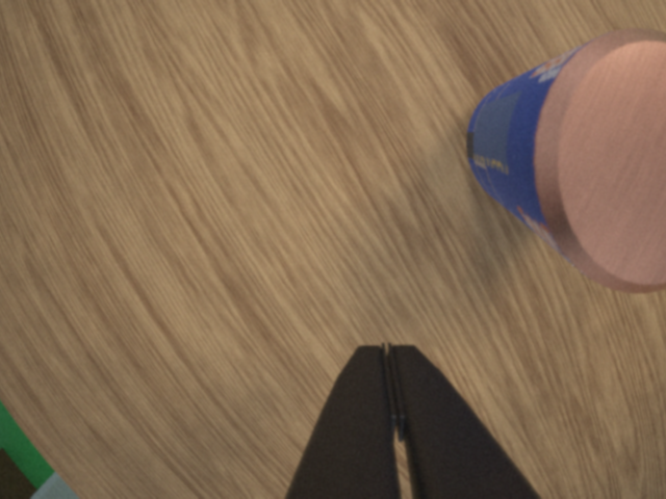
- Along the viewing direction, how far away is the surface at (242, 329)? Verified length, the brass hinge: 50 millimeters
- 245 millimeters
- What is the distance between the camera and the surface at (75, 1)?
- 205 millimeters
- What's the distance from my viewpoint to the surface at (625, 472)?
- 229 millimeters
